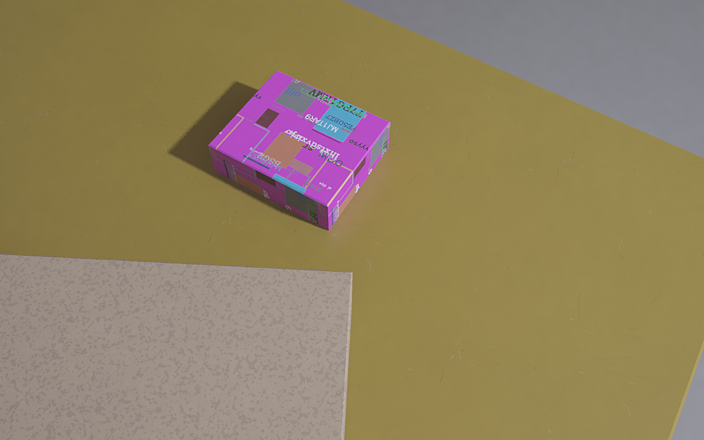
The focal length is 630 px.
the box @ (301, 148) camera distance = 38.5 centimeters
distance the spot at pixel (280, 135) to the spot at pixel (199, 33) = 14.3 centimeters
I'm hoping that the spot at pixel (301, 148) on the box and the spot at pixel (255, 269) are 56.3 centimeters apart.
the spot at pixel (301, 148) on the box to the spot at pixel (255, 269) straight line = 9.5 centimeters
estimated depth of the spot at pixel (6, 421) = 28.1 centimeters
